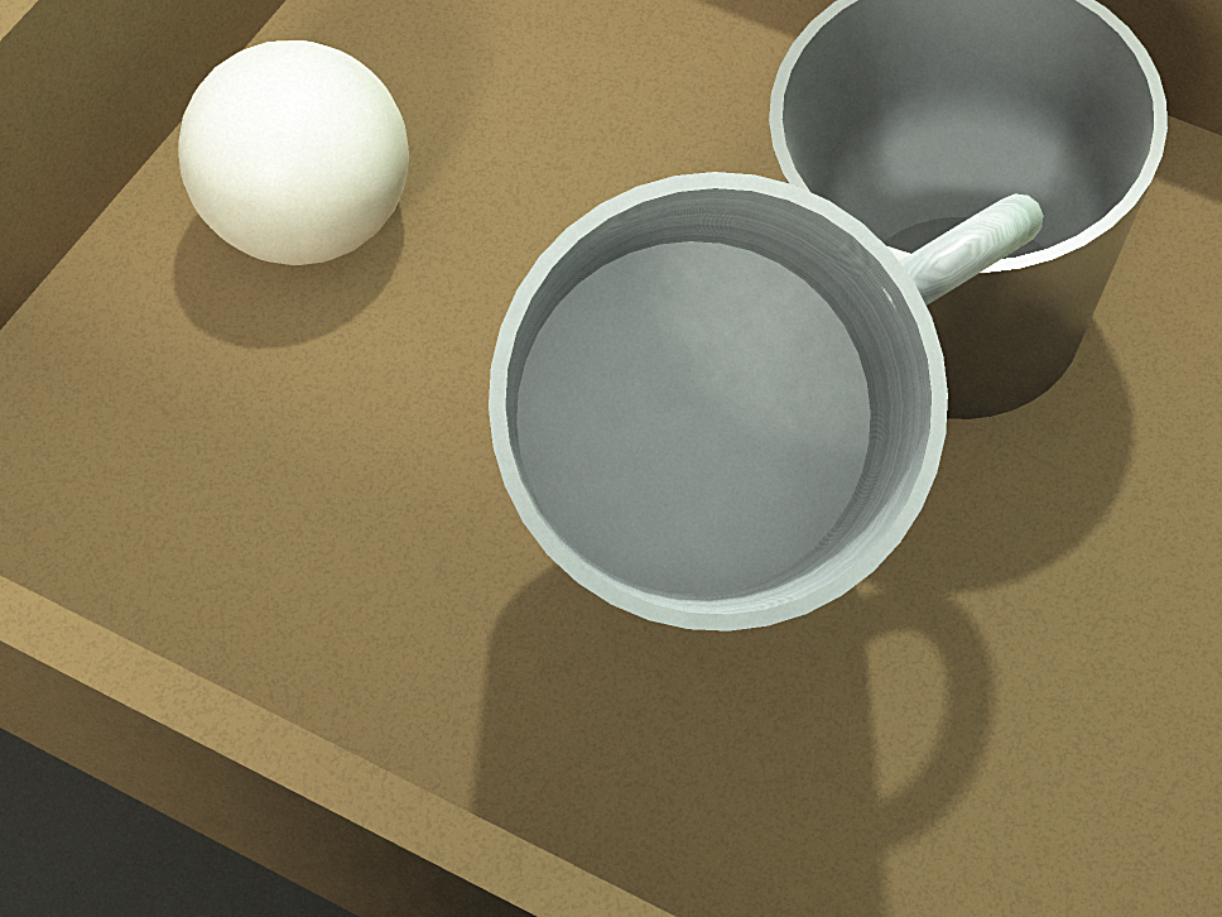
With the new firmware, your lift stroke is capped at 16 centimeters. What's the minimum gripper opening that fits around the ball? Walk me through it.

Depth: about 56.0 cm
Edges: (178, 152), (408, 152)
Size in the image = 408 - 178 = 230 px
Focal length: about 2250 px
True size = depth * size in the image / focal length = 56.0 * 230 / 2250 = 5.7 cm
